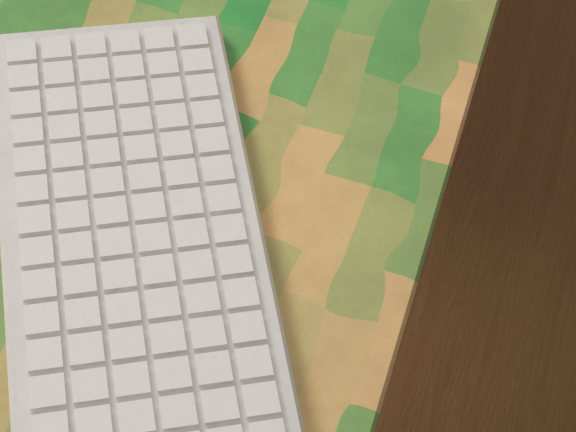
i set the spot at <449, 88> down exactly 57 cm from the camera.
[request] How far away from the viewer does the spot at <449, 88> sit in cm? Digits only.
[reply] 57
